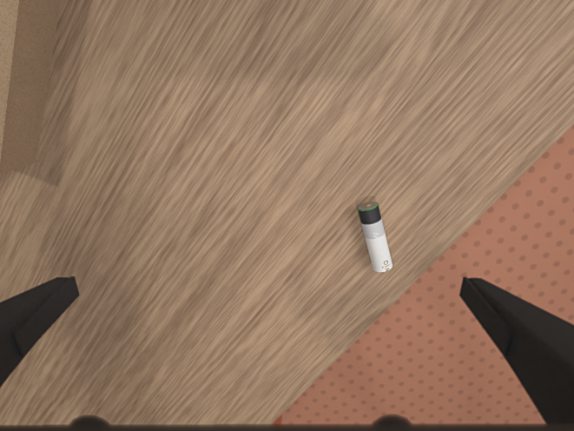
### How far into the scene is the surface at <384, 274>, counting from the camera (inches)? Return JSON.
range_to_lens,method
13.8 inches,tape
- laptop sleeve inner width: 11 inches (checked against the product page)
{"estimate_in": 13.8}

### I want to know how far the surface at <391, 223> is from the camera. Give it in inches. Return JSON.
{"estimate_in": 13}

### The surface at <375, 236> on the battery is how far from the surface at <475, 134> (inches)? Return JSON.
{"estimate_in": 4.6}

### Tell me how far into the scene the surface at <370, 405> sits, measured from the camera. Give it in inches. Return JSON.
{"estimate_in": 69}

